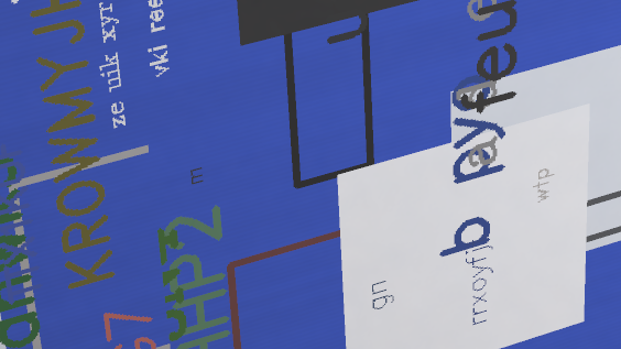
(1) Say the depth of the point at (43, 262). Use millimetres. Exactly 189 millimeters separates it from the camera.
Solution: 189 millimeters
